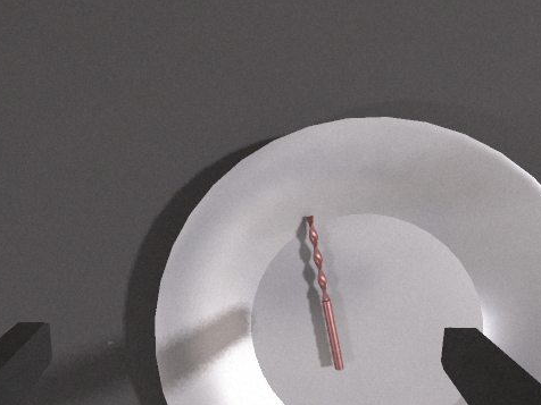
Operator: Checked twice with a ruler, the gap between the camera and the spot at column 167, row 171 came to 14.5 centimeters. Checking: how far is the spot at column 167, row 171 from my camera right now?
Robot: 14.5 centimeters.
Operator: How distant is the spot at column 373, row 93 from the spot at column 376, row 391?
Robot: Around 9.1 centimeters.
